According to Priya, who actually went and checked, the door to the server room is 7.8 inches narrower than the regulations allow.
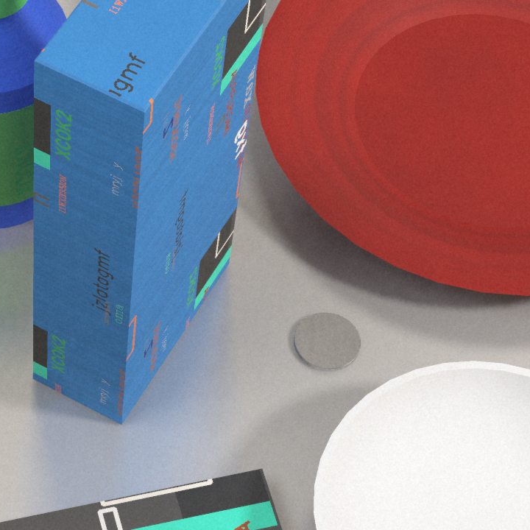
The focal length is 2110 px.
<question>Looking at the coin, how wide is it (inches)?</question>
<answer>1 inch</answer>
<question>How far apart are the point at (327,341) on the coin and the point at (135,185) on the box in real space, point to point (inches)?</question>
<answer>6.6 inches</answer>
